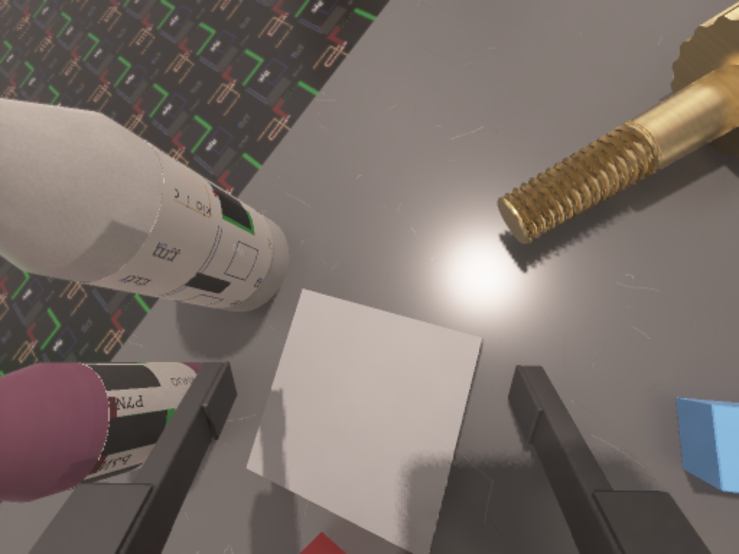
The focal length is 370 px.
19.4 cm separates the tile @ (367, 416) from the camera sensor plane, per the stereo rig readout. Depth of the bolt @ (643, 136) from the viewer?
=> about 15.1 cm
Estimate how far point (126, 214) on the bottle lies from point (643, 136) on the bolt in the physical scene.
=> about 20.6 cm
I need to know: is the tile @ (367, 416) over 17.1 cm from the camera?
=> yes
